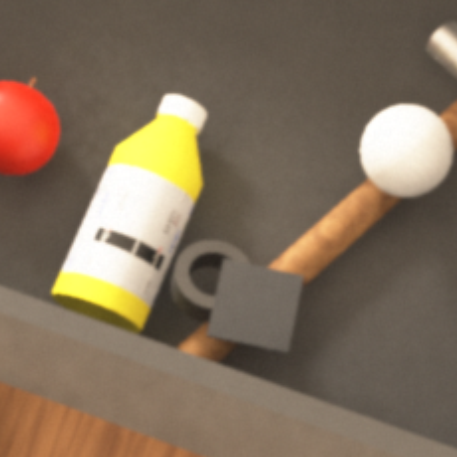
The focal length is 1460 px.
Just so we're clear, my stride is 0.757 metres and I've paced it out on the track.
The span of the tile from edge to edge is 0.05 metres.
